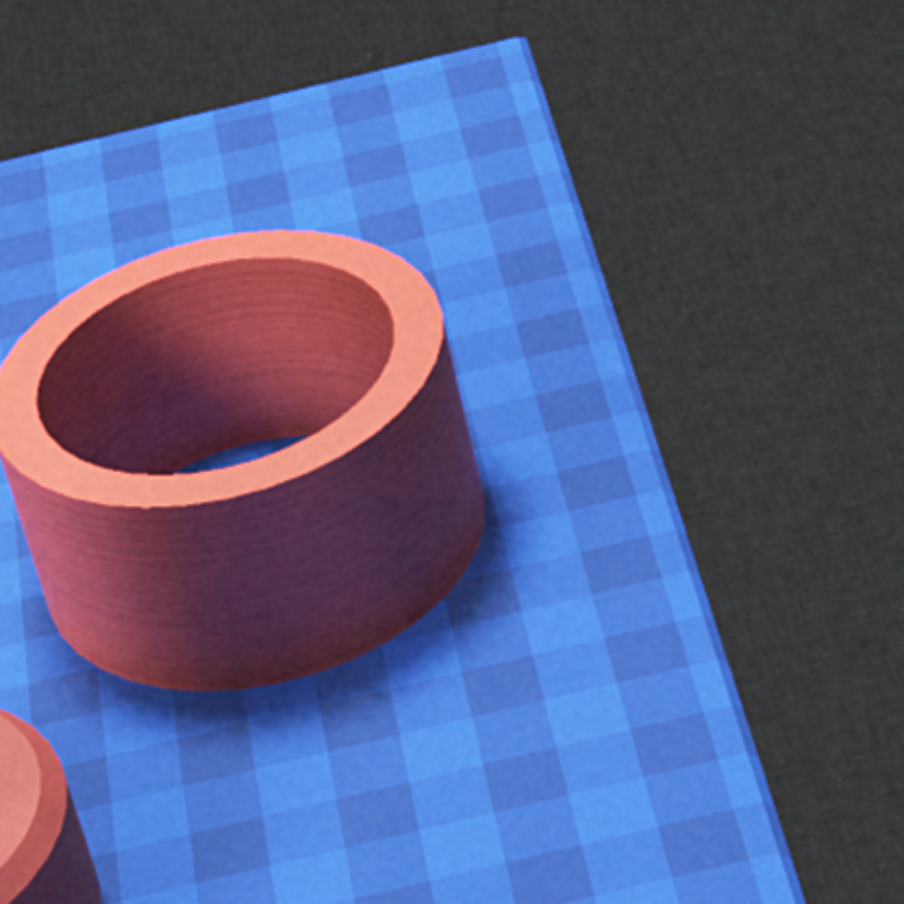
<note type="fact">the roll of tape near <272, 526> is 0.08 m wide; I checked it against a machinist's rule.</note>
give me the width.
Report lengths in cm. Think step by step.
Physical span = 8.0 cm (from the question)
So the width is 8.0 cm.
